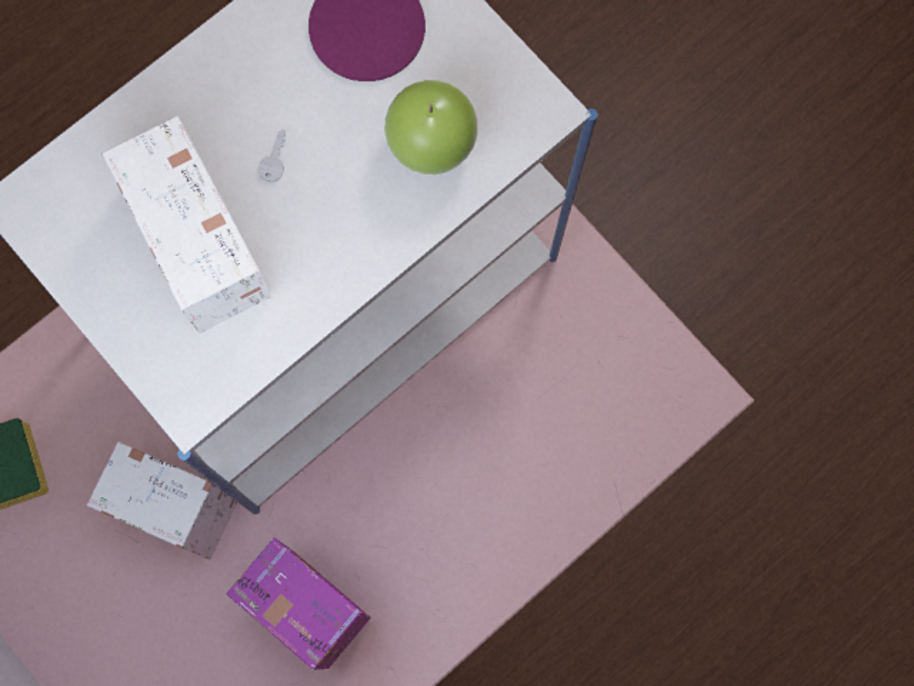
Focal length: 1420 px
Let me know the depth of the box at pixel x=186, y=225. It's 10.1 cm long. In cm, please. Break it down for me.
Real size ≈ 10.1 cm (your figure)
Opposite edges: (140, 134), (233, 315)
Size in pixels = √((233 - 140)² + (315 - 134)²) = 203 px
Depth = focal length · real size / size in pixels = 1420 · 10.1 / 203 = 70.7 cm
